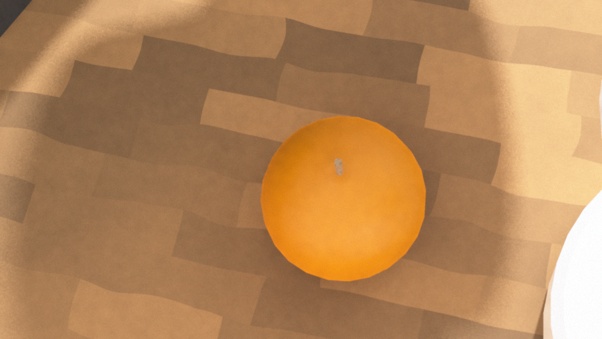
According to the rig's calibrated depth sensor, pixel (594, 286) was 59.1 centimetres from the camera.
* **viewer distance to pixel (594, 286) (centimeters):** 59.1
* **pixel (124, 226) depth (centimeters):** 66.9
